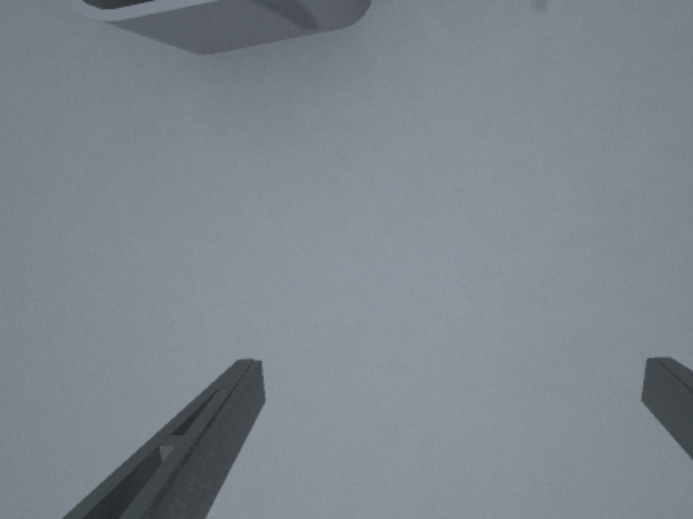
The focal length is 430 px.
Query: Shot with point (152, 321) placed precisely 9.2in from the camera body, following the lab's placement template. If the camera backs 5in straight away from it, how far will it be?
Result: That comes to 14.2in.
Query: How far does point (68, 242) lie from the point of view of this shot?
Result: The camera is 9in from point (68, 242).
